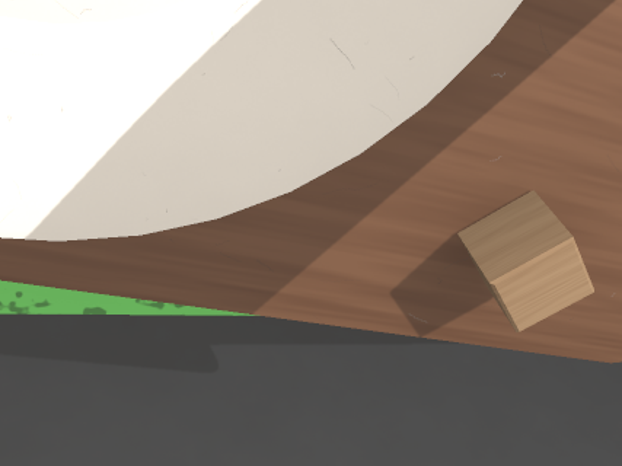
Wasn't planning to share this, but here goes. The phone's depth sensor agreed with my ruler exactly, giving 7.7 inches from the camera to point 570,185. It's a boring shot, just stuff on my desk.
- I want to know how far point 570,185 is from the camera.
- 7.7 inches.
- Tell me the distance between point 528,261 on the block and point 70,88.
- Approx. 4.4 inches.
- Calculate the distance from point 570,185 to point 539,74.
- Approx. 1.4 inches.
